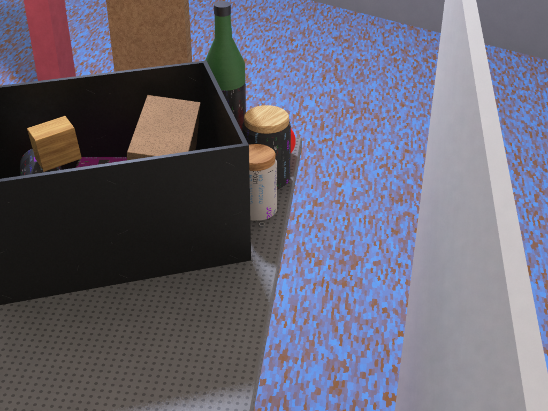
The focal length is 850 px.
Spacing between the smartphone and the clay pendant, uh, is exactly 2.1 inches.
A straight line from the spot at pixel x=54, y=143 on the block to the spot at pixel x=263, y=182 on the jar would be 13.6 inches long.
